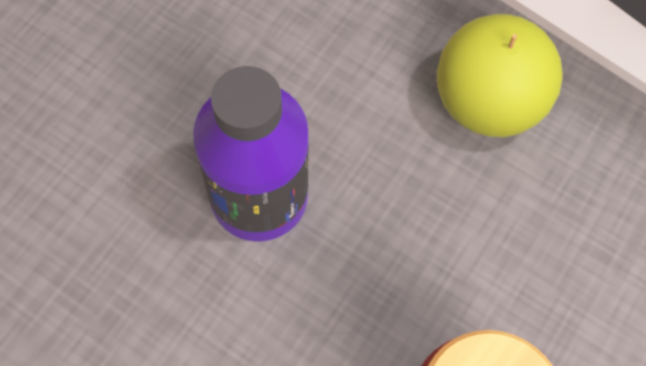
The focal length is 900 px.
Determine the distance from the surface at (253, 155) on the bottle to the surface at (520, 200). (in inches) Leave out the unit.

6.6

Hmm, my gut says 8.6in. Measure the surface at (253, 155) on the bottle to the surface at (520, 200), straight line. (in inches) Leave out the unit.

6.6

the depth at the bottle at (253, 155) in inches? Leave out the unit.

15.6

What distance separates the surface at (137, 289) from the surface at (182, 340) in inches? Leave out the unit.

1.4

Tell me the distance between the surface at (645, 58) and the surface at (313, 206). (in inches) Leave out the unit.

8.3

